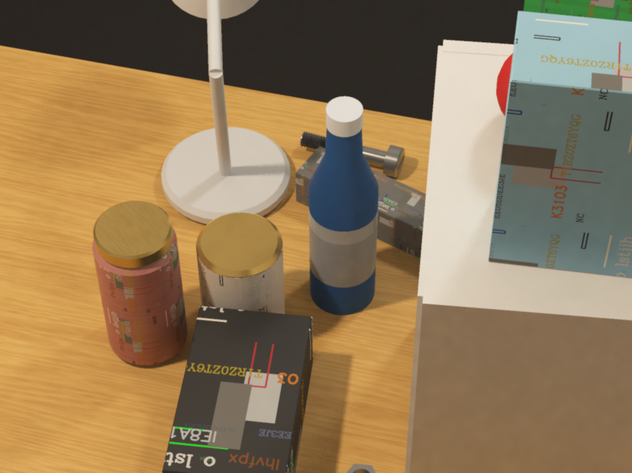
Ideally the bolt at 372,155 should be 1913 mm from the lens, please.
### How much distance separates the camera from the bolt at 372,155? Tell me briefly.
It's 1468 mm away.

